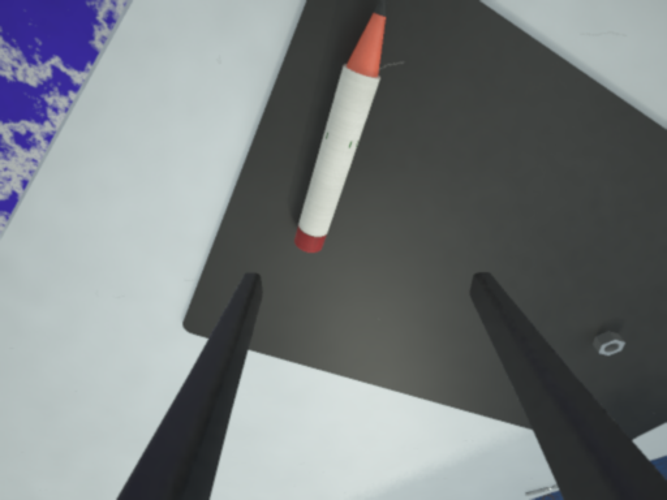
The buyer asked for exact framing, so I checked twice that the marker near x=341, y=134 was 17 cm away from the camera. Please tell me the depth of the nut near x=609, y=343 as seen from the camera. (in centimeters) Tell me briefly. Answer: 27.7 centimetres from the camera.
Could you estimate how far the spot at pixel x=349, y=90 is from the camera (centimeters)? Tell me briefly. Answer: That's 15.9 centimetres.
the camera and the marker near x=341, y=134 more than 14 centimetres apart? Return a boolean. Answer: true
